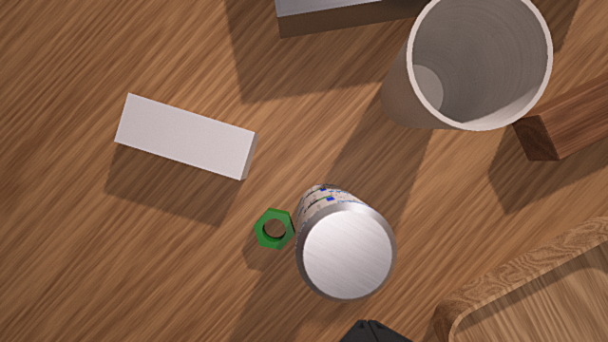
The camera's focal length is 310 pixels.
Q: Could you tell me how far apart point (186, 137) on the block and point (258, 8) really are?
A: 135 millimetres
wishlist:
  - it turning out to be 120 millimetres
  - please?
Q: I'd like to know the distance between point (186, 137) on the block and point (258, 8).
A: 135 millimetres
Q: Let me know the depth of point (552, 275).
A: 295 millimetres
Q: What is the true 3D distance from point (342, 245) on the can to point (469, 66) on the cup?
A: 184 millimetres
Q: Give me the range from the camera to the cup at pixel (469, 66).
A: 245 millimetres
